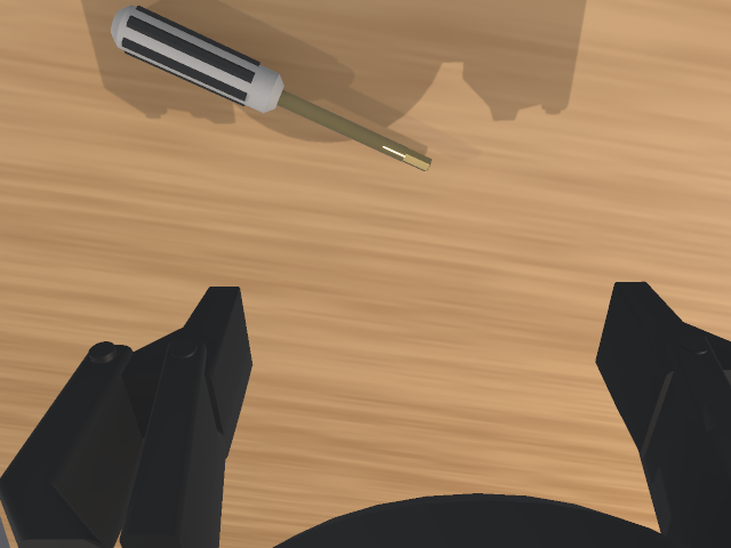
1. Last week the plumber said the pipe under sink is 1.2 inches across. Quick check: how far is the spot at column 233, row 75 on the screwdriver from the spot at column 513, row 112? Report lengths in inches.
3.9 inches
